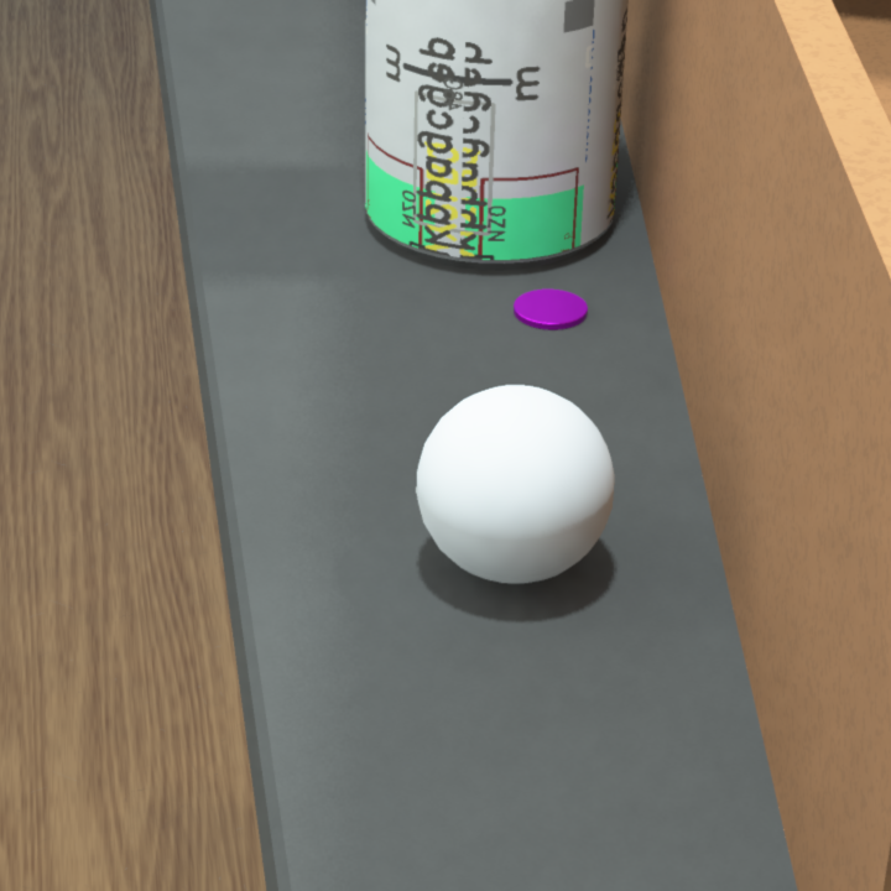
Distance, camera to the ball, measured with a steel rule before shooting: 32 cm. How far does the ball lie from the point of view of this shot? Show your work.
Distance from the camera ≈ 32.0 cm, as given
There's nothing to calculate: the depth is 32.0 cm.
